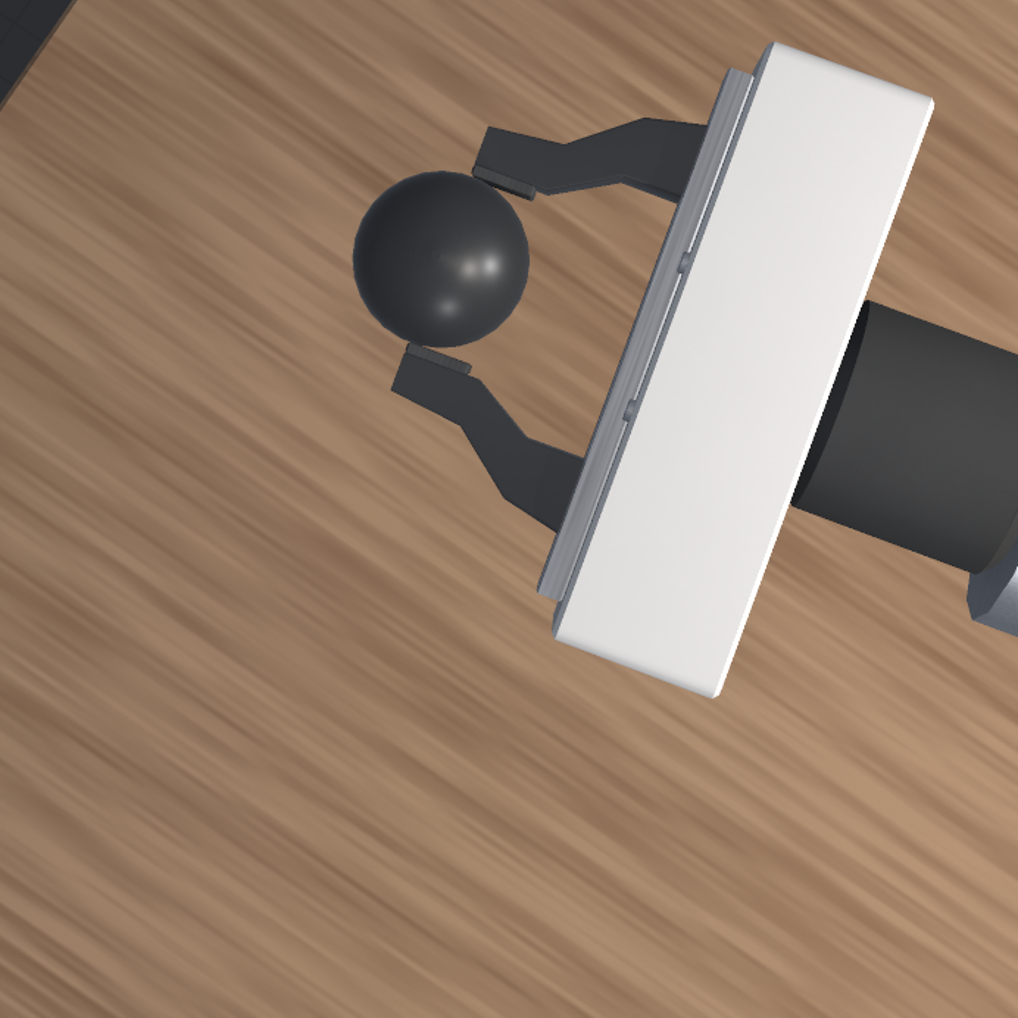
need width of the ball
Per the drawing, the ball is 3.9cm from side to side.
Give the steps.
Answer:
Actual span = 3.9 cm (given)
No estimate is needed, so the answer is 3.9 cm.
